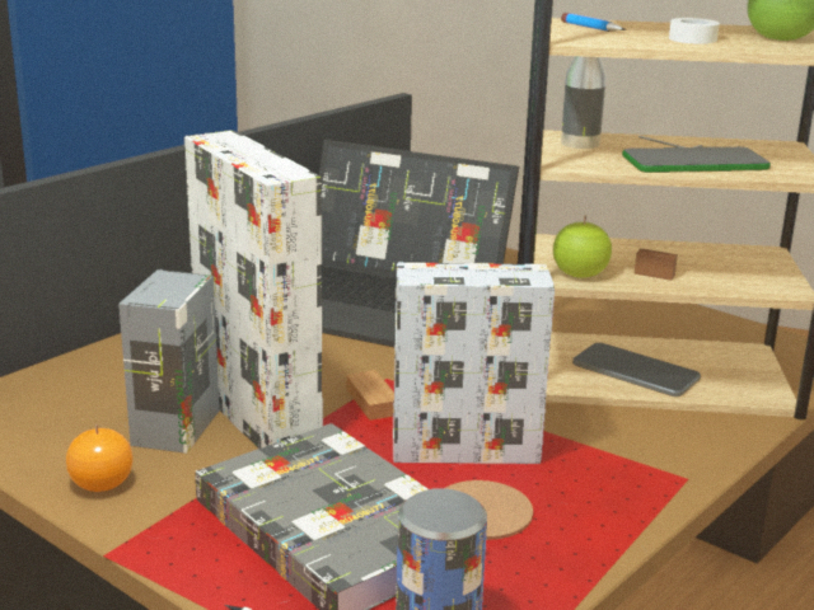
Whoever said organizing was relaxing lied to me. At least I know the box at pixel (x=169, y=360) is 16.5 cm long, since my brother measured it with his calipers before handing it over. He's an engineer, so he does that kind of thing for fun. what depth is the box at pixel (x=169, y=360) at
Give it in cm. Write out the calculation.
True size = 16.5 cm (as stated)
Edge pixels: (165, 270), (173, 450)
Apparent size = sqrt((173 - 165)**2 + (450 - 270)**2) = 180 px
Focal length ~ 1150 px
Depth = focal length * true size / apparent size = 1150 * 16.5 / 180 = 105.4 cm
